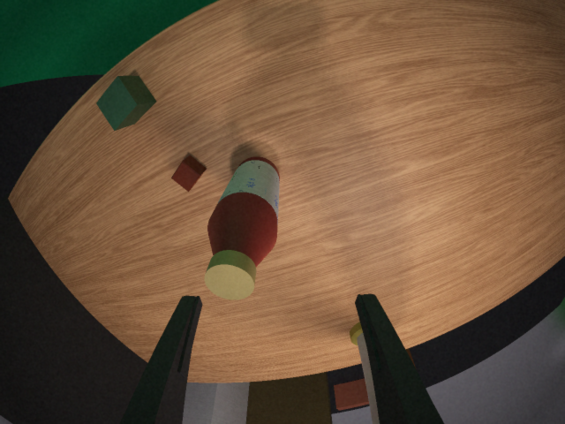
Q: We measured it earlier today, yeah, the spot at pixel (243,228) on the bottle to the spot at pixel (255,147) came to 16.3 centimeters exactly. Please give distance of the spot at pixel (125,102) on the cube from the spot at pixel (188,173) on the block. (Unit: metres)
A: 0.126 m
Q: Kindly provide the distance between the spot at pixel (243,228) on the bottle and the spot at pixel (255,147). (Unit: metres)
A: 0.163 m
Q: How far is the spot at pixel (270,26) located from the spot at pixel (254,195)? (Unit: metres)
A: 0.213 m
